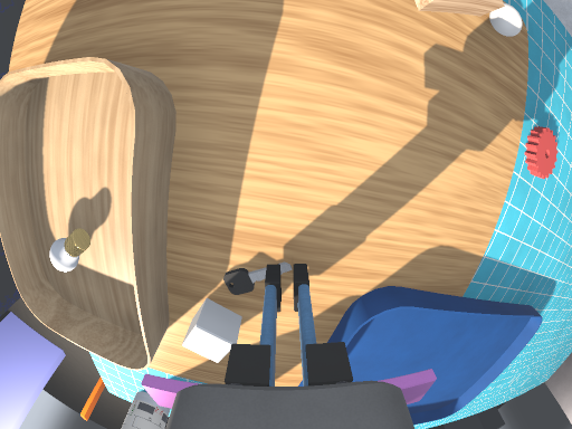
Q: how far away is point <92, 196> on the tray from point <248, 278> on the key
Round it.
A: 5 in
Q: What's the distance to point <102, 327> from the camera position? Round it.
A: 7 in
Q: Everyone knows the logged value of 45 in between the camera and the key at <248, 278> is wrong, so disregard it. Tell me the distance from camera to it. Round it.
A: 6 in
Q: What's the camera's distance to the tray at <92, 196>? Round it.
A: 5 in
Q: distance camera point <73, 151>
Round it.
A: 5 in
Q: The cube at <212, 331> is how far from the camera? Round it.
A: 6 in
